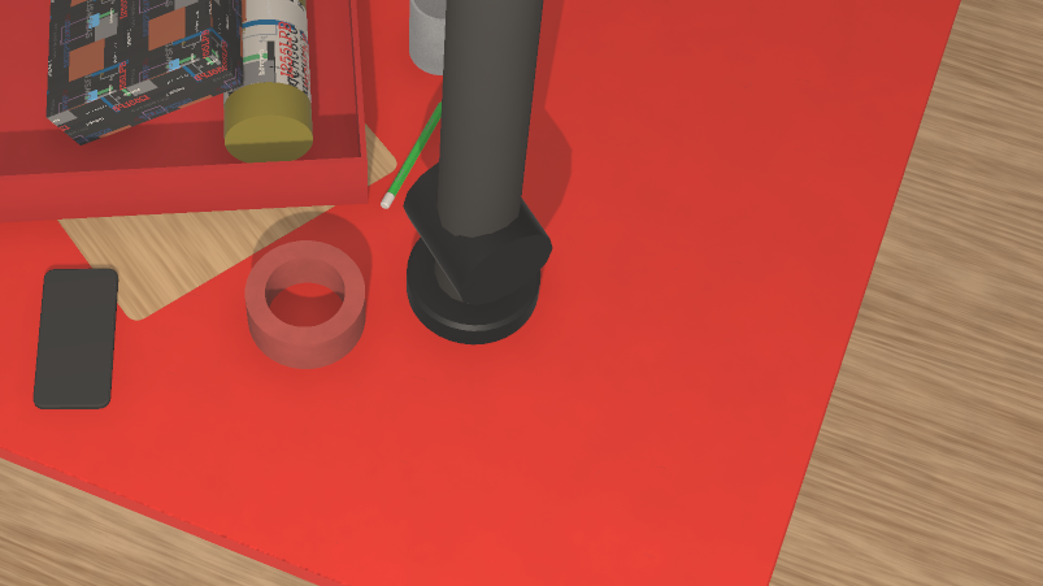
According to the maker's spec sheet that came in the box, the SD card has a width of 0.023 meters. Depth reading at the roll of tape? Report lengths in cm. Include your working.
Physical size ~ 11.1 cm
Endpoints: (246, 304), (364, 304)
Apparent size = 364 - 246 = 118 px
Focal length ~ 1920 px
Distance = focal length * physical size / apparent size = 1920 * 11.1 / 118 = 180.6 cm
